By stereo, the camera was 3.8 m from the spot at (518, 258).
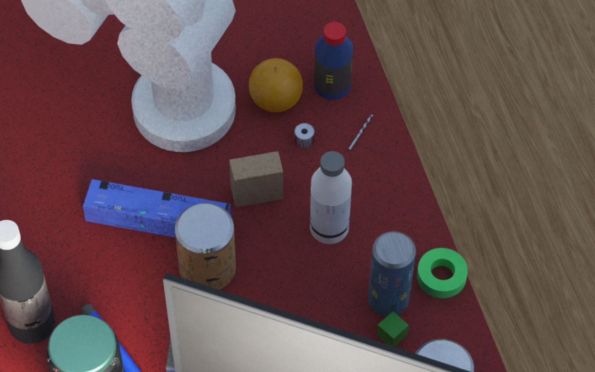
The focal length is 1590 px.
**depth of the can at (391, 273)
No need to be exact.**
2.4 m.

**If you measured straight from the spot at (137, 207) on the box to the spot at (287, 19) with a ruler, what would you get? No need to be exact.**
0.5 m.

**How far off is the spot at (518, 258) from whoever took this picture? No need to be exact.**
3.8 m.

